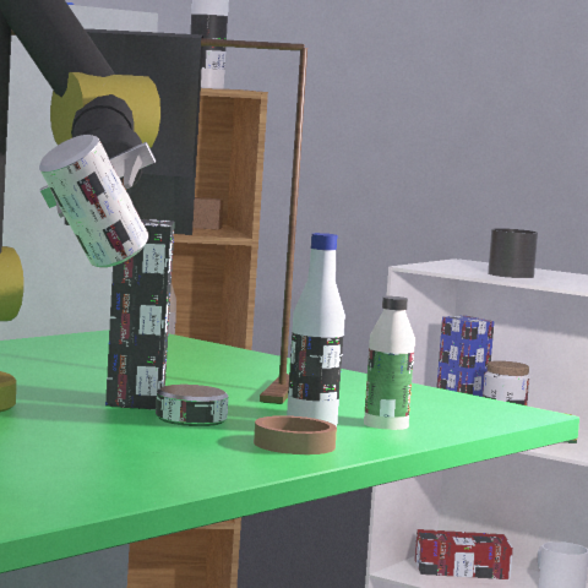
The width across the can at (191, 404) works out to 0.08 meters.
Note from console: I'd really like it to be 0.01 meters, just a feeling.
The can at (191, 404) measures 0.08 meters across.
